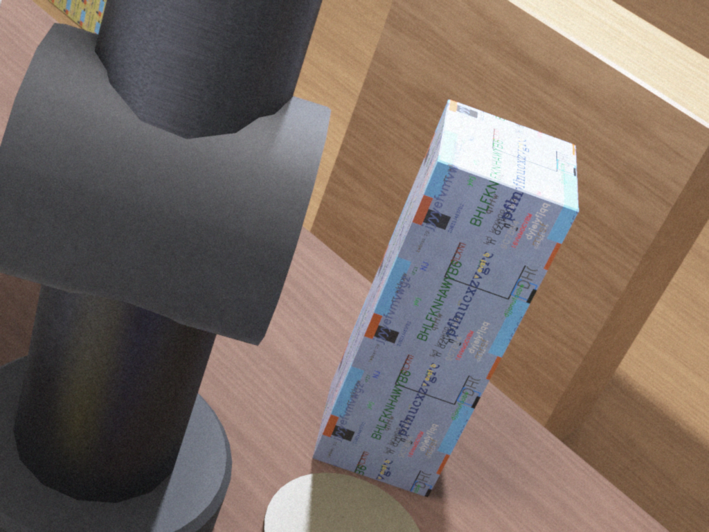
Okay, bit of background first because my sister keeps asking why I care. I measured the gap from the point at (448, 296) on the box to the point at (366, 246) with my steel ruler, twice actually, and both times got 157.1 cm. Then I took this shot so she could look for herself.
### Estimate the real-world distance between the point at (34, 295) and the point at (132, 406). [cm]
23.3 cm.

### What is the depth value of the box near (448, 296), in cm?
61 cm.

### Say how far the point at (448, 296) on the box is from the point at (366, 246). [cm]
157.1 cm.

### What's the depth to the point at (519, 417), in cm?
78.9 cm.

